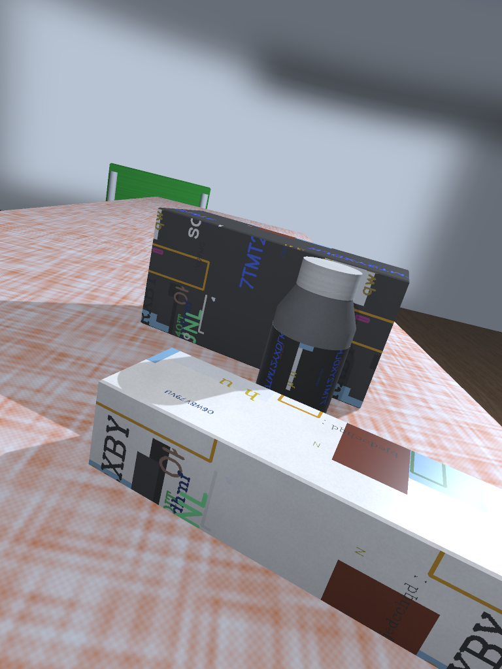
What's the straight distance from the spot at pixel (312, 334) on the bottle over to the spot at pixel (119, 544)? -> 11.5 cm.
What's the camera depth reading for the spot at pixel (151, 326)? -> 30.1 cm.
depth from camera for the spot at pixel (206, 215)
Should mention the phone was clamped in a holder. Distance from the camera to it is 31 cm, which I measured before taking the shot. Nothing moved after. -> 31 cm.
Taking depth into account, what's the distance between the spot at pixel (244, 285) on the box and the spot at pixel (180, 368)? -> 11.6 cm.
